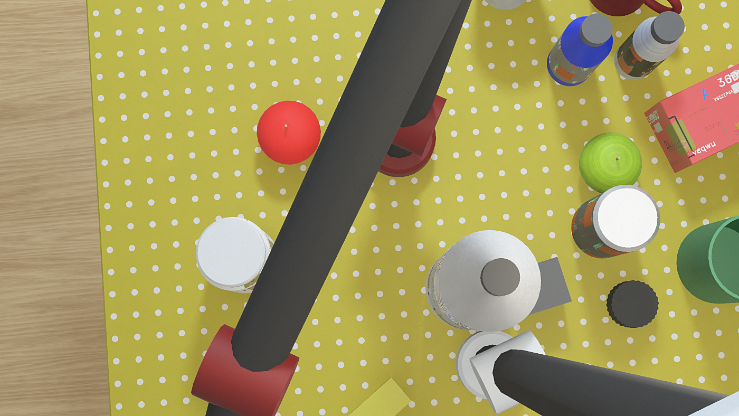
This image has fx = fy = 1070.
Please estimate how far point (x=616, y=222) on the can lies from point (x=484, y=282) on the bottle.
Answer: 25cm
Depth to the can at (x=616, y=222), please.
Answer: 104.8cm
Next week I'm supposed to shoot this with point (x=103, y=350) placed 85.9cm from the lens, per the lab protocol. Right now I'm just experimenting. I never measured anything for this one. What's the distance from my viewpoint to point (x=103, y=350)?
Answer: 178.4cm
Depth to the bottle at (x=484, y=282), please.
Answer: 85.3cm
